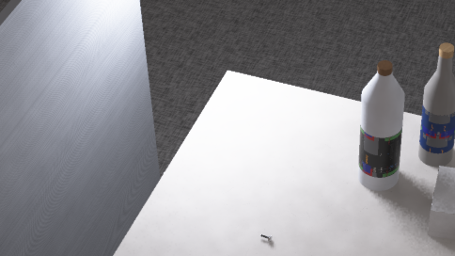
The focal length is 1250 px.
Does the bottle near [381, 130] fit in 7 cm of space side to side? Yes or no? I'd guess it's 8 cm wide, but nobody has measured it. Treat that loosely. No.
